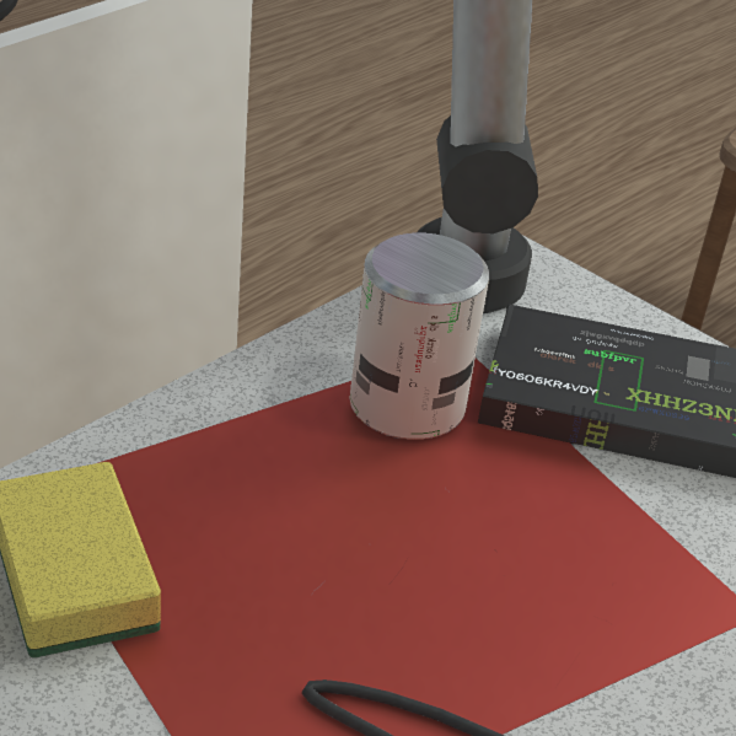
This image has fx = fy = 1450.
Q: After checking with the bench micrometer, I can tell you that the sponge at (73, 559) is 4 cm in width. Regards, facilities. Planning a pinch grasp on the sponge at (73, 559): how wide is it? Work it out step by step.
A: Actual size = 4.0 cm (given)
Answer: 4.0 cm
